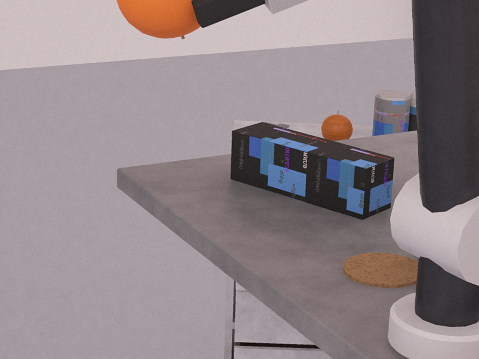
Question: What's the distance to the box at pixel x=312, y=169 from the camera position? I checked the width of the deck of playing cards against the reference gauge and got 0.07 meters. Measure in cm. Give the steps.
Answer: True size ≈ 8.9 cm
Edge pixels: (302, 201), (319, 137)
Size in pixels = sqrt((319 - 302)^2 + (201 - 137)^2) = 66 px
Focal length ≈ 1200 px
Distance = focal length * true size / size in pixels = 1200 * 8.9 / 66 = 161.8 cm
